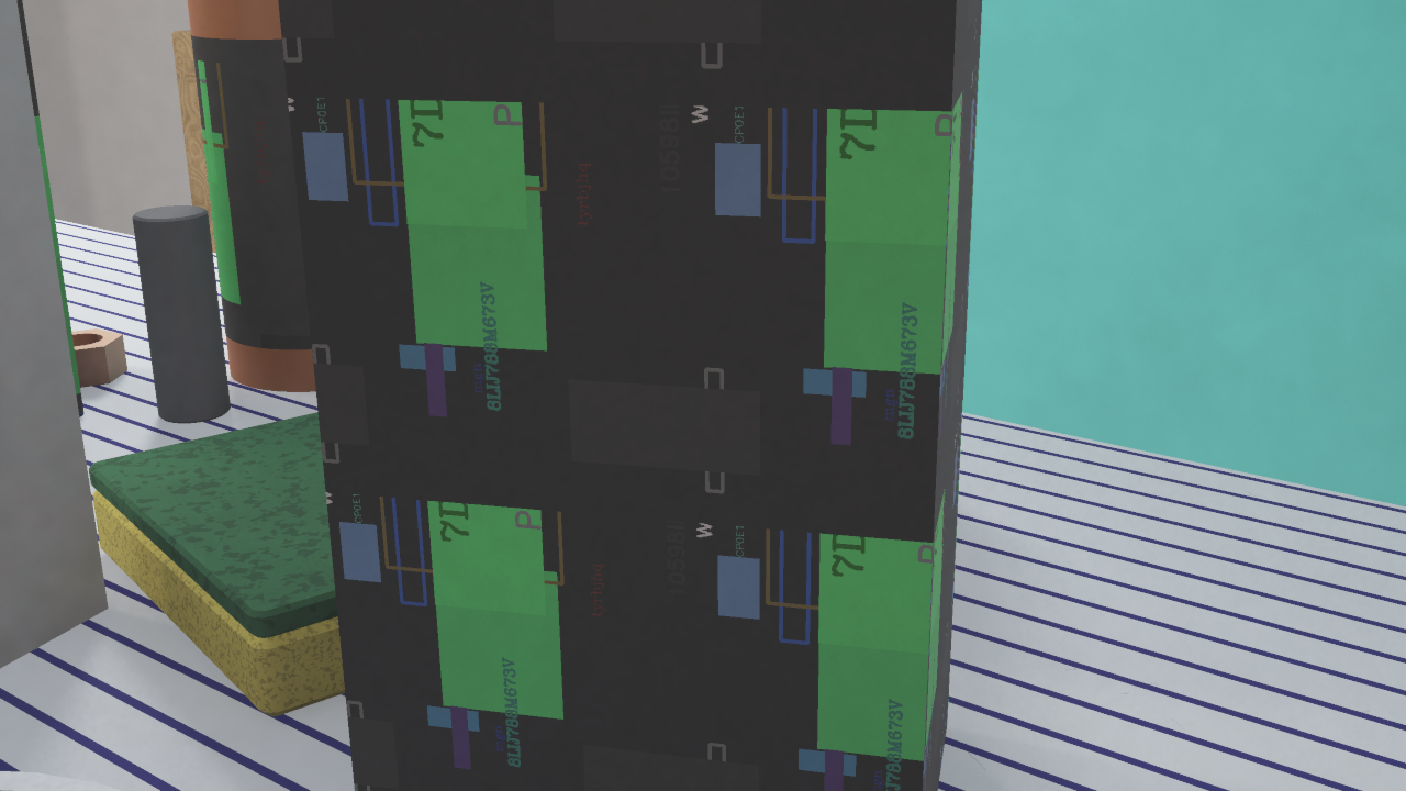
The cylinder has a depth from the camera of 46.5 cm.
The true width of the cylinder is 2.2 cm.
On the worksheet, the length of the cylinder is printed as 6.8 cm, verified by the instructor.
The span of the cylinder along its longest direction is 6.8 cm.
